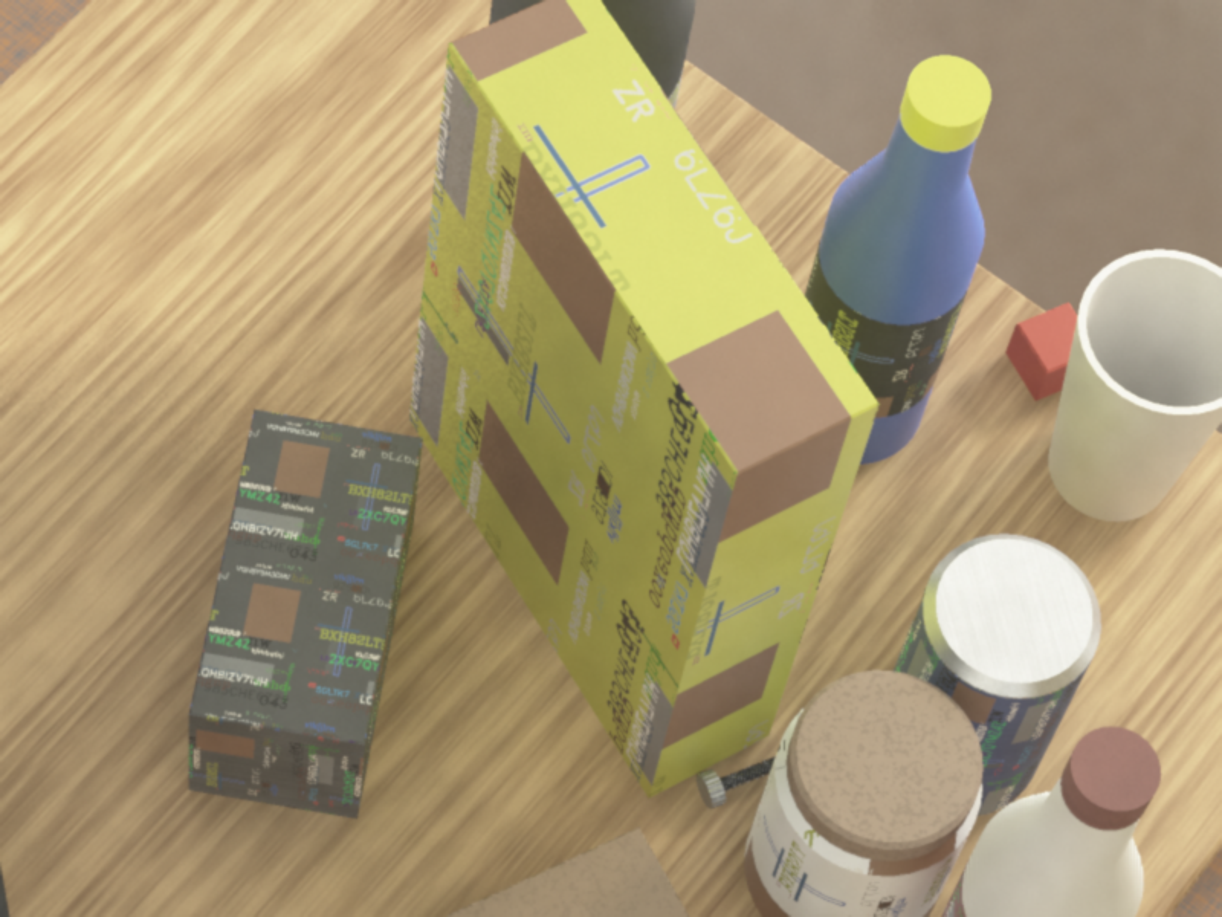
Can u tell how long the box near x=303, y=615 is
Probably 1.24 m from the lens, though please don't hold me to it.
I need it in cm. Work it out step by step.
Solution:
Depth ≈ 144.5 cm
Endpoints: (266, 803), (337, 424)
Size in pixels = √((337 − 266)² + (803 − 424)²) = 386 px
Focal length ≈ 3790 px
Real size = depth × size in pixels ÷ focal length = 144.5 × 386 ÷ 3790 = 14.7 cm
